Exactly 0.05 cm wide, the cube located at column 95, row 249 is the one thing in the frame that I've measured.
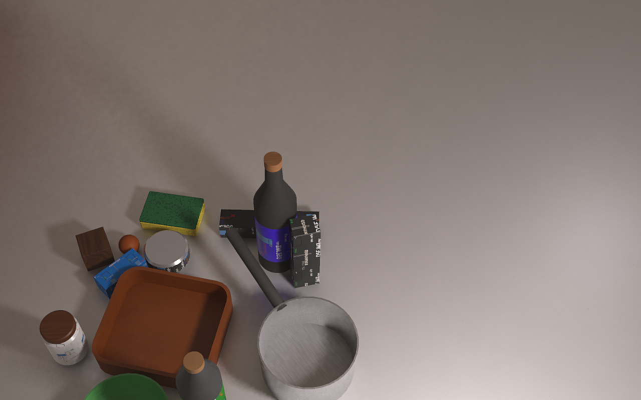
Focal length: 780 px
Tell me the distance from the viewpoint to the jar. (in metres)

1.3 metres

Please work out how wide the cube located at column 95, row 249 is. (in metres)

That 0.05 cm doesn't fit this picture. I'd estimate 0.05 metres.

